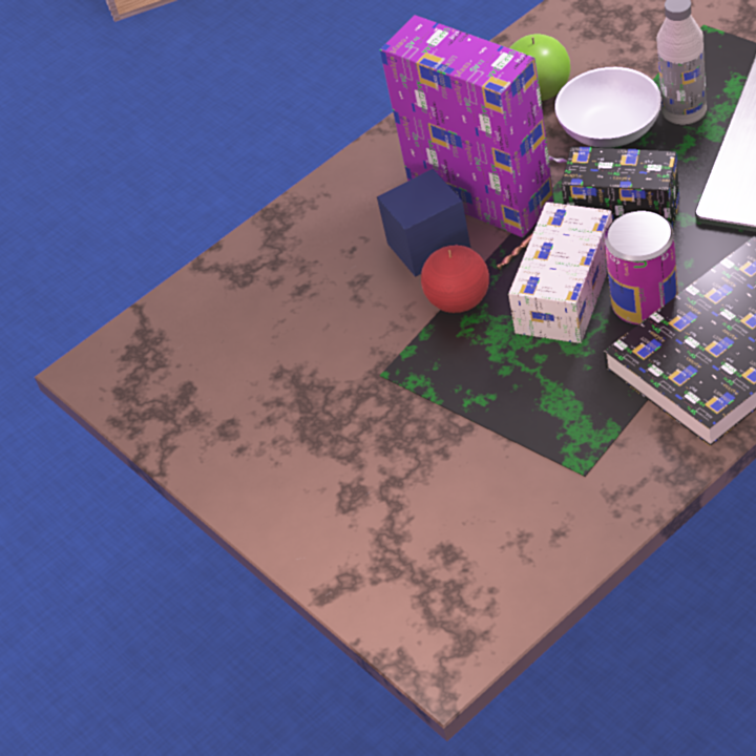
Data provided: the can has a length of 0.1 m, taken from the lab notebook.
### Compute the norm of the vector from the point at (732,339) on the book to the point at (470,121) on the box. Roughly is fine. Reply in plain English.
Measured in 3D, the distance from the point at (732,339) on the book to the point at (470,121) on the box is 0.3 m.

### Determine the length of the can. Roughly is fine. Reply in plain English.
Along its longest axis, the can measures 0.1 m.

